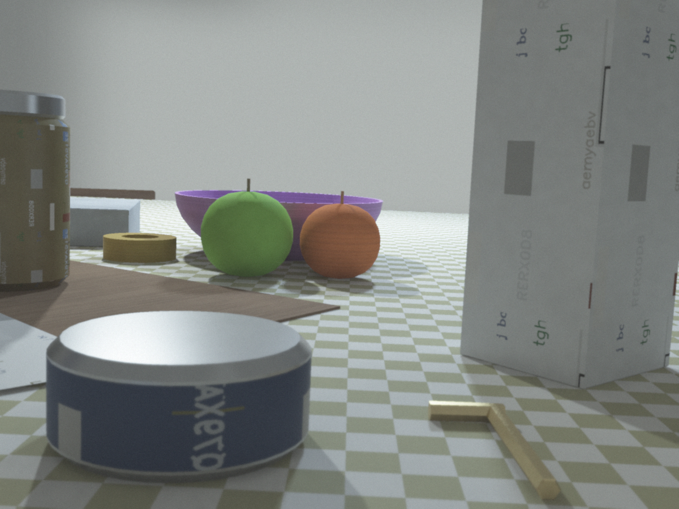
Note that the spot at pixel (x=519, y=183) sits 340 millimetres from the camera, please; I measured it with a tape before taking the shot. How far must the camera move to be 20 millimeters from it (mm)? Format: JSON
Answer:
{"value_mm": 320}
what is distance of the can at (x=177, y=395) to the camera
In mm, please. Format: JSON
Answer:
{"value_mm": 207}
